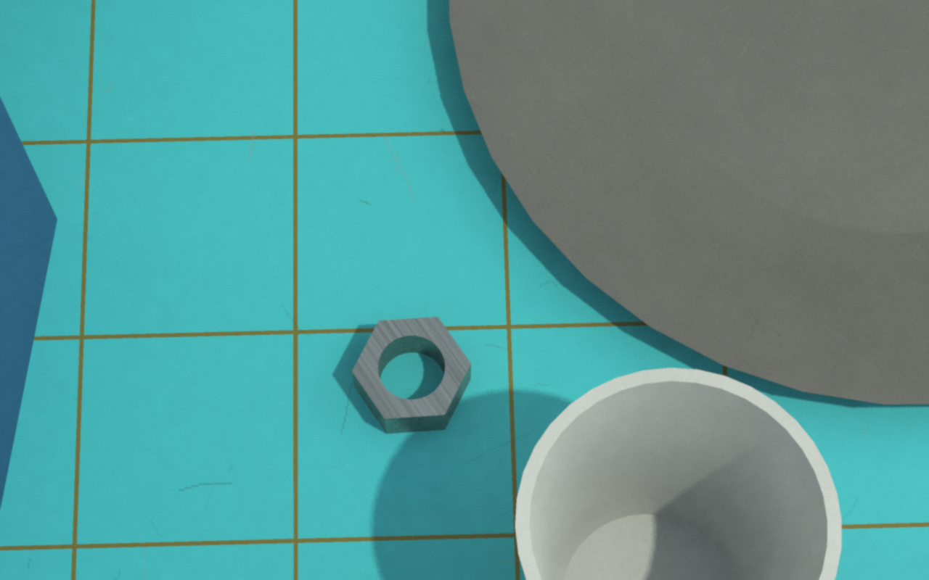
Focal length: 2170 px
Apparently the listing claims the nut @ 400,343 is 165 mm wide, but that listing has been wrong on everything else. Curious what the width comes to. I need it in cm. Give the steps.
Distance from the camera ≈ 53.8 cm
Opposite edges: (353, 379), (470, 371)
Size in pixels = √((470 − 353)² + (379 − 371)²) = 117 px
Real size = distance from the camera × size in pixels / focal length = 53.8 × 117 / 2170 = 2.9 cm
